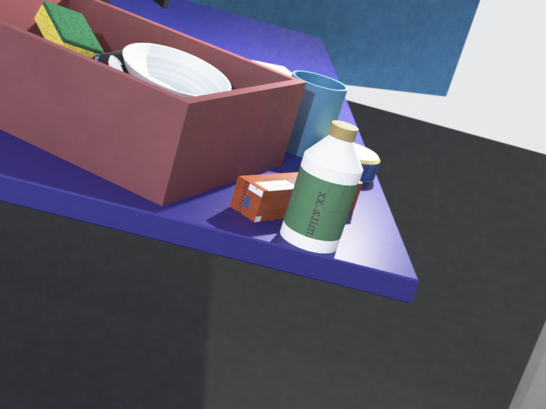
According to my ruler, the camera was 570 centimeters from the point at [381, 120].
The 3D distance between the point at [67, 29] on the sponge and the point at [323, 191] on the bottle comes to 41.2 centimeters.
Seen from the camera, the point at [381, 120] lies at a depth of 570 centimeters.
